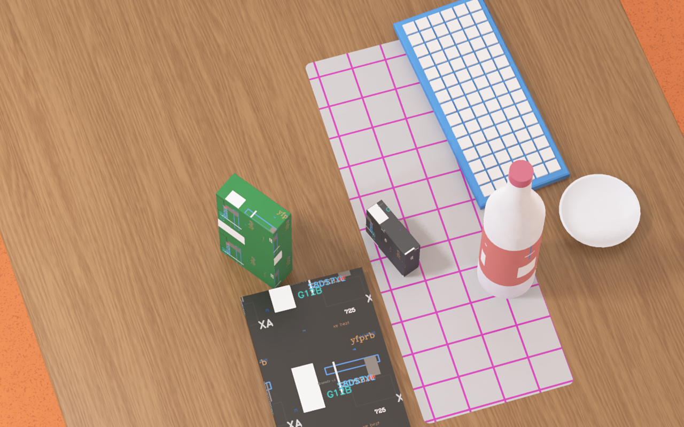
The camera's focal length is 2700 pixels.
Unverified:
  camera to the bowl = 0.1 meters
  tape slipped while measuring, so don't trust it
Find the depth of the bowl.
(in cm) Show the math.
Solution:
Physical size ≈ 10.6 cm
Opposite edges: (559, 210), (639, 210)
Apparent size = 639 - 559 = 80 px
Depth = focal length * physical size / apparent size = 2700 * 10.6 / 80 = 357.8 cm
